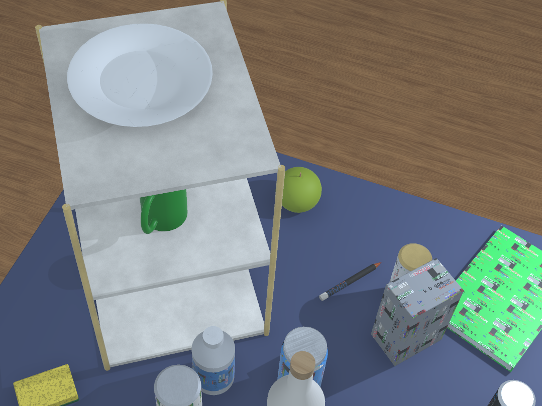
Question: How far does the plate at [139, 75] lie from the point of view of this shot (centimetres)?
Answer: 109 cm

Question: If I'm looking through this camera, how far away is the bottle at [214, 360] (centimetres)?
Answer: 122 cm

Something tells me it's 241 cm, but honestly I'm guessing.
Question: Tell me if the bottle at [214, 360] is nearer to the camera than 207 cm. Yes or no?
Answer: yes

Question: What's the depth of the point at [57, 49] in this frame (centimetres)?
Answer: 112 cm

